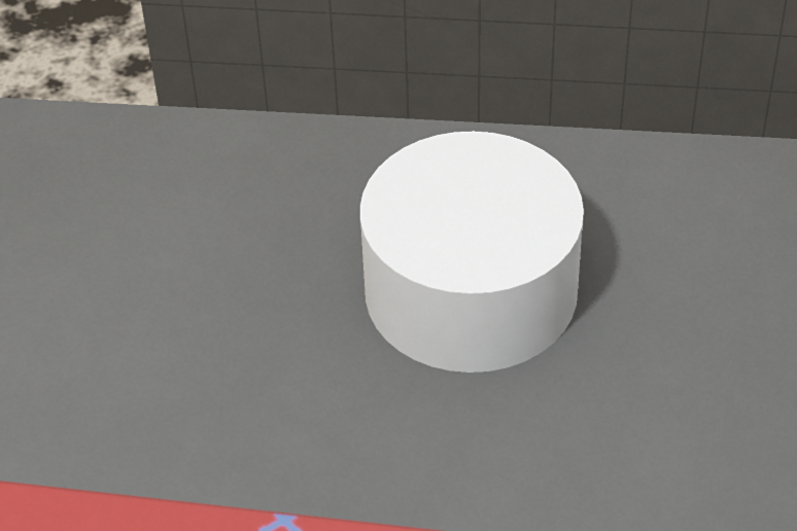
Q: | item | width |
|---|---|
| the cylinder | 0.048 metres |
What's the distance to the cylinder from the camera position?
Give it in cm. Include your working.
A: Physical span = 4.8 cm (your figure)
Edges: (362, 252), (580, 252)
Apparent span = 580 − 362 = 218 px
Focal length ≈ 1790 px
Distance from the camera = focal length × physical span ÷ apparent span = 1790 × 4.8 ÷ 218 = 39.4 cm
